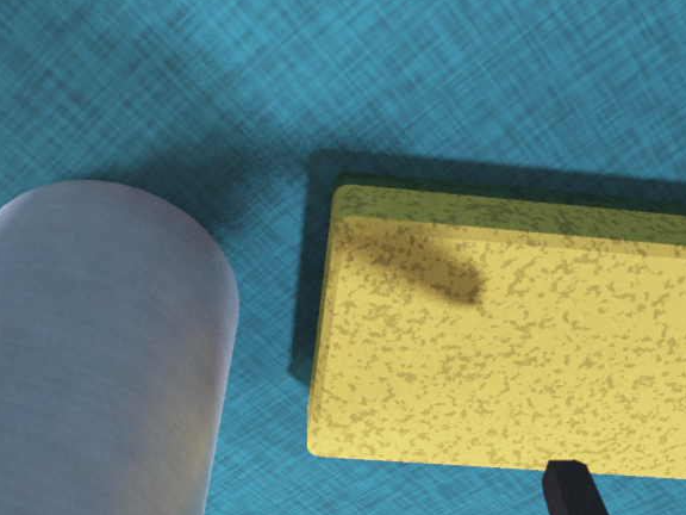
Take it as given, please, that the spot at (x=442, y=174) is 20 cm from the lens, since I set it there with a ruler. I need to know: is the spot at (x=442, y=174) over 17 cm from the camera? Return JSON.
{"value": true}
